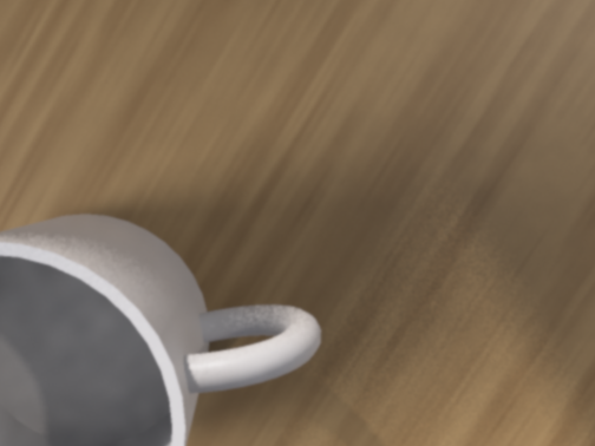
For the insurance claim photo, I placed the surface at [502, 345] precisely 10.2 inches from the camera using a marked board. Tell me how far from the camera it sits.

The answer is 10.2 inches.

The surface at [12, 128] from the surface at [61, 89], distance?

It comes to 1 inch.

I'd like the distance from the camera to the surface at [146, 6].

That's 9.2 inches.

